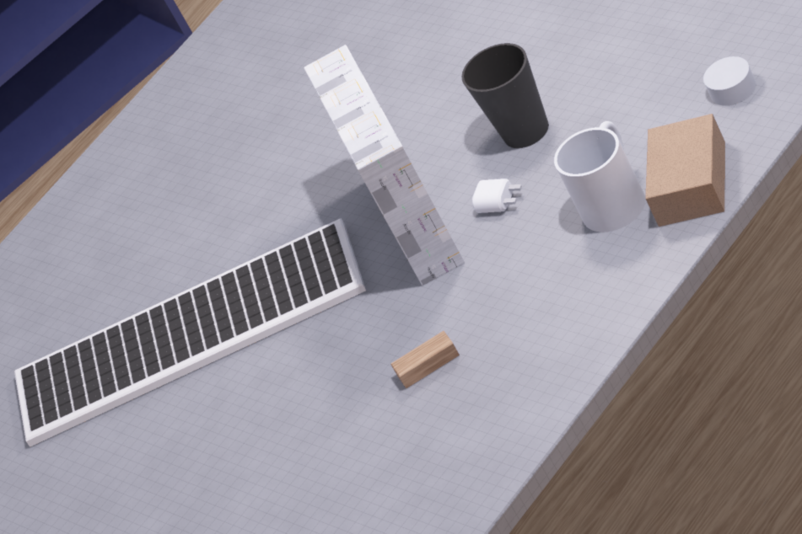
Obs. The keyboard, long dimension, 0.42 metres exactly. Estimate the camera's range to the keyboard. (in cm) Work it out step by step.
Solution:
Actual span = 42.0 cm (as stated)
Edges: (21, 409), (354, 254)
Apparent span = √((354 - 21)² + (409 - 254)²) = 367 px
Focal length ≈ 3090 px
Distance = focal length · actual span / apparent span = 3090 · 42.0 / 367 = 353.6 cm
